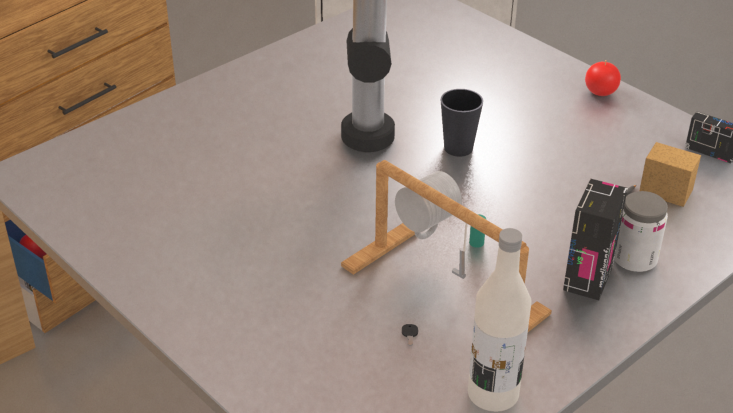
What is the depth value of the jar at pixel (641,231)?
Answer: The range from the camera to the jar at pixel (641,231) is 1.81 m.
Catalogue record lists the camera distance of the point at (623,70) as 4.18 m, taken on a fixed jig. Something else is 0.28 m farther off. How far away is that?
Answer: That would be 4.46 m.
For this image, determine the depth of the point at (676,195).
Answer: The distance between the lens and the point at (676,195) is 2 m.
